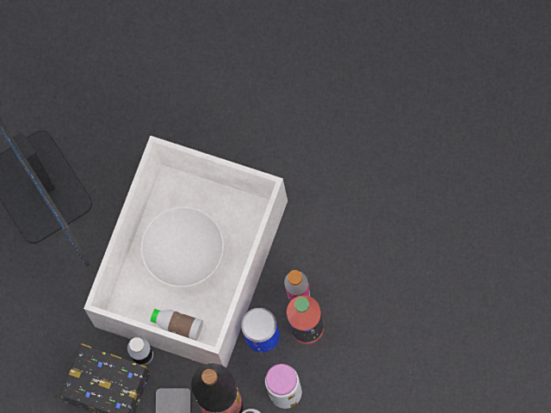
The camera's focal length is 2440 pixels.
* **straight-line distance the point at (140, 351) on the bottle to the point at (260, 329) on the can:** 0.26 m
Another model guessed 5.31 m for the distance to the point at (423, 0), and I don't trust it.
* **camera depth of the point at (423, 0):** 5.43 m
